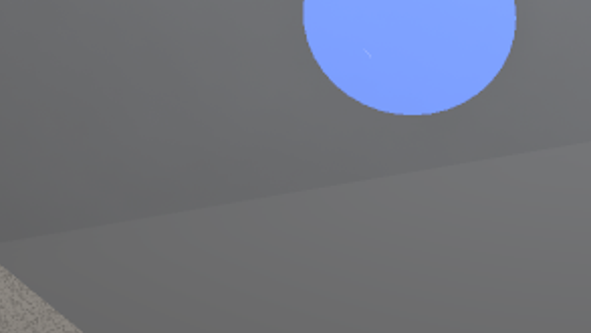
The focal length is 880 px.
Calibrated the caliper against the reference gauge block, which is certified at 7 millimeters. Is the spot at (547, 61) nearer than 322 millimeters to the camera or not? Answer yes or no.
no
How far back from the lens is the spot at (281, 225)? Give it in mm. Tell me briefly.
The spot at (281, 225) sits 477 millimeters from the camera.
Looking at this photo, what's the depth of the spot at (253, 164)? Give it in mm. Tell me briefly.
In camera coordinates, the spot at (253, 164) has a depth of 456 millimeters.
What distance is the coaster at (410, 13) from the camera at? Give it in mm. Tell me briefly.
Measured from the camera, the coaster at (410, 13) is 393 millimeters away.
